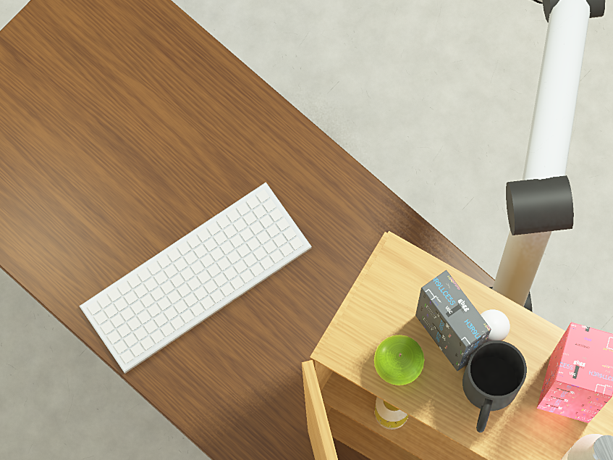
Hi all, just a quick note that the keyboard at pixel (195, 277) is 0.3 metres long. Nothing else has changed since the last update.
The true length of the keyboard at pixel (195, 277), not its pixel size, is 0.3 metres.
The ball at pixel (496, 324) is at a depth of 1.9 metres.
